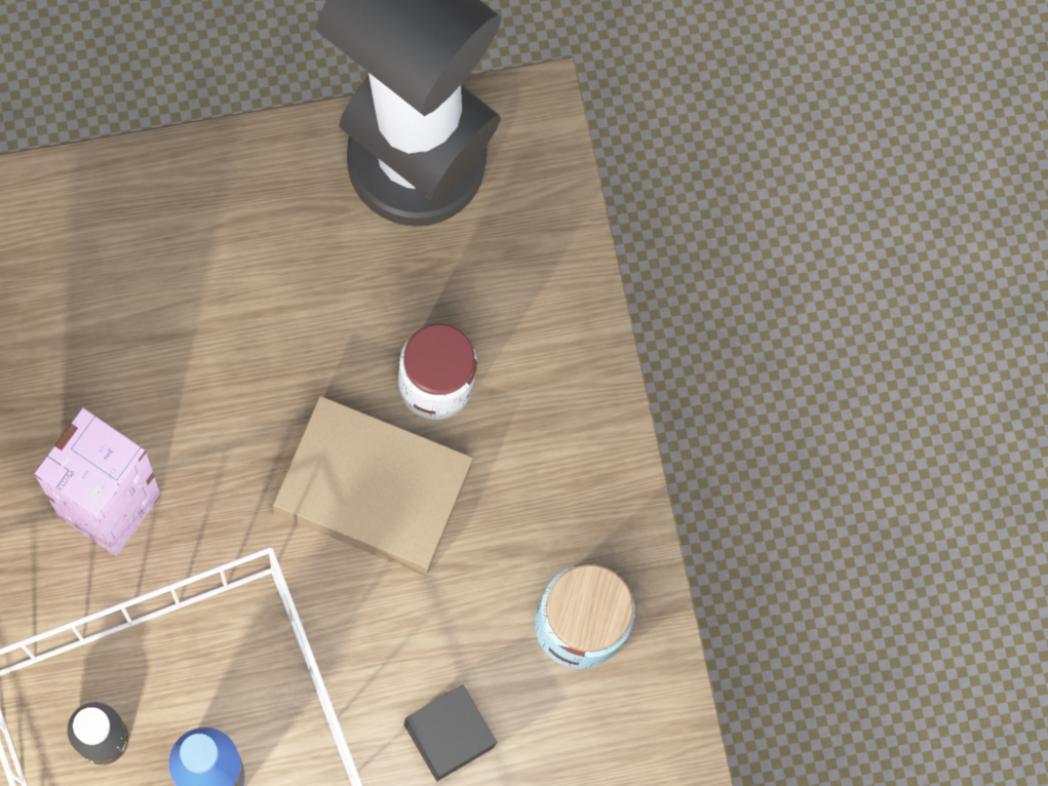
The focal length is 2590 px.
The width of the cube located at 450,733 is 0.06 meters.
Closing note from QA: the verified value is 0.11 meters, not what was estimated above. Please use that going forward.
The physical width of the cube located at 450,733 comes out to 0.11 meters.
